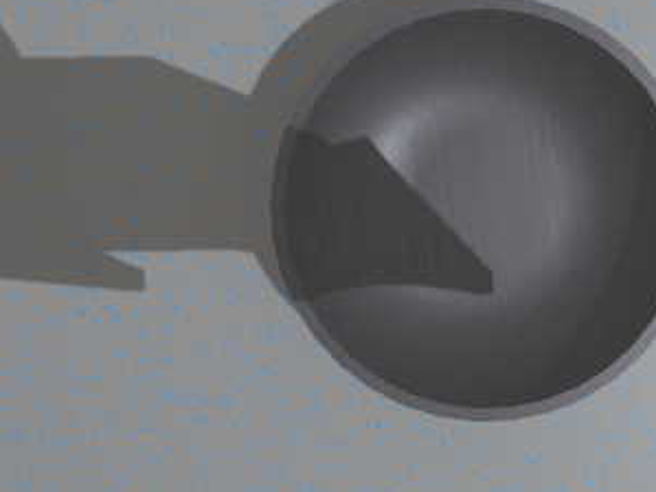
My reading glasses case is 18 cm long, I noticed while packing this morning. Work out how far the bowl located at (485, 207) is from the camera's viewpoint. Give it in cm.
19.8 cm
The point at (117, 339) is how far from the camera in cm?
23.1 cm
